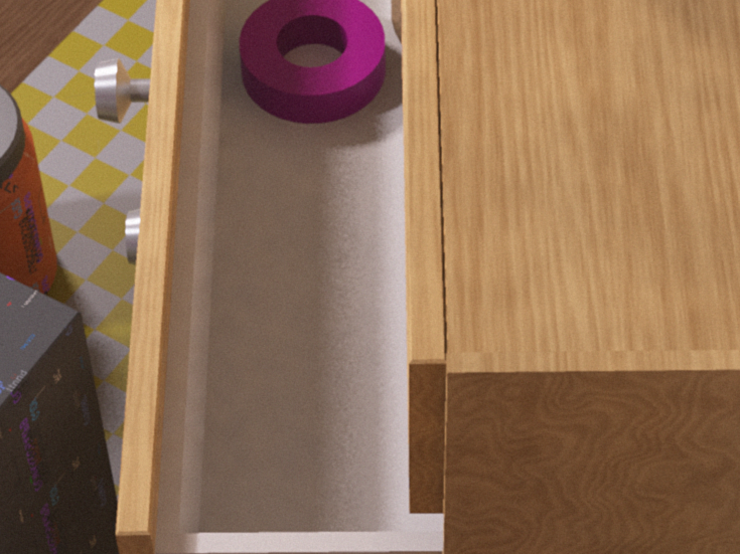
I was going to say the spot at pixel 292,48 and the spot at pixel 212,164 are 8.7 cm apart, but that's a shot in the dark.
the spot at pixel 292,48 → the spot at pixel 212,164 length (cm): 9.3
